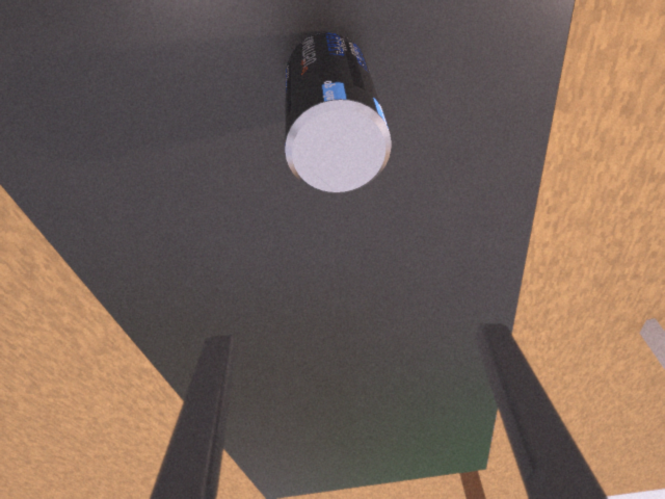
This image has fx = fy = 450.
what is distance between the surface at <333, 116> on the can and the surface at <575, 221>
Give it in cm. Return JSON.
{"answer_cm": 160.8}
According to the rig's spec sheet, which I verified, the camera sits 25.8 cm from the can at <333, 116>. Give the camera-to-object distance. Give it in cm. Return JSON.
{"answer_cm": 25.8}
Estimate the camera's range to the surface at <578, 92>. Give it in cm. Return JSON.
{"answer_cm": 126.2}
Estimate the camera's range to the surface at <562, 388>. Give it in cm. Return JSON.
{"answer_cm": 247.9}
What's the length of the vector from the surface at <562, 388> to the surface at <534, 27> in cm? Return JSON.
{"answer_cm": 258.3}
